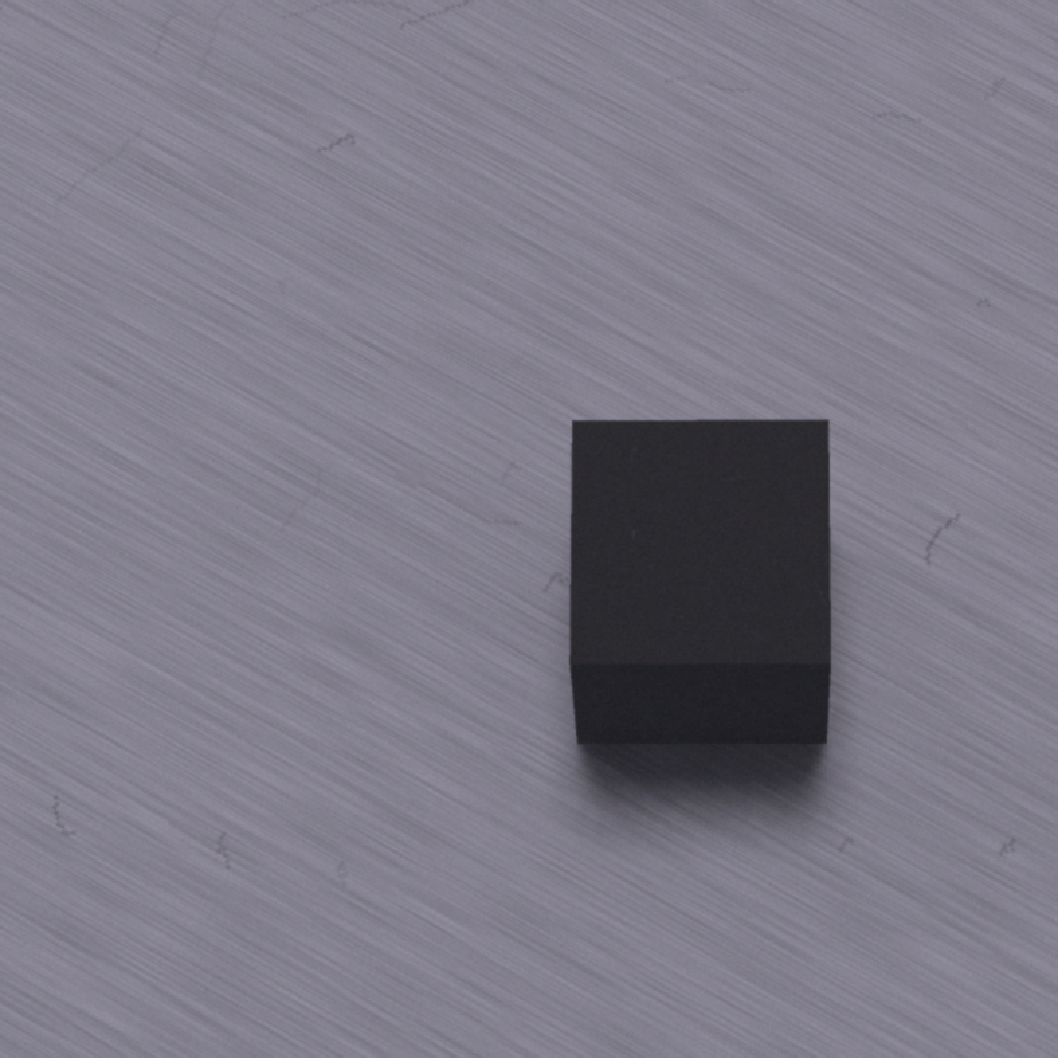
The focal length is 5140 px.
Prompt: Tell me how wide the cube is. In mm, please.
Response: 35mm

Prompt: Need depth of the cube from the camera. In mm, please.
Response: 690mm

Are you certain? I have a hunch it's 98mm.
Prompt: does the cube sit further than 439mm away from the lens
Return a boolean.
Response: true

